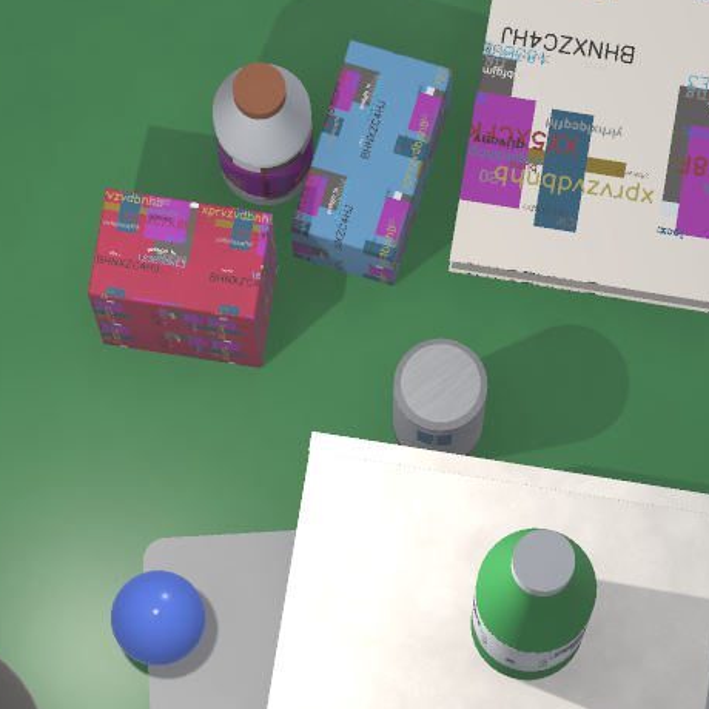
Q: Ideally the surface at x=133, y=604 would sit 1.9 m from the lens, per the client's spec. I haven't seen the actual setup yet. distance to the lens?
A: 2.47 m
